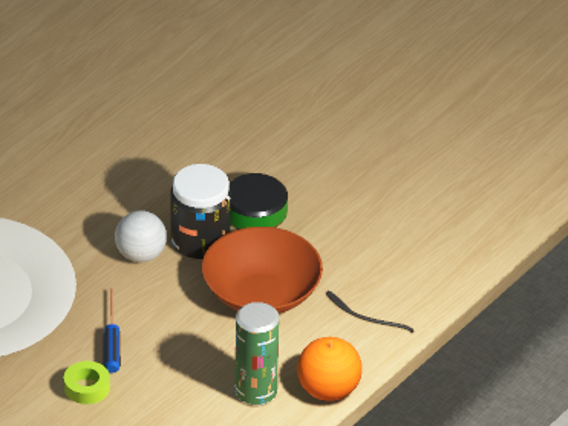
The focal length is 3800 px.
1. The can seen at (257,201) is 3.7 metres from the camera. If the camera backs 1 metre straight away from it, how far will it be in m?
4.7 metres.
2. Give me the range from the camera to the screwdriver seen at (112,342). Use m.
Roughly 3.57 metres.
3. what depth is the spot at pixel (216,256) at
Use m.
Roughly 3.64 metres.
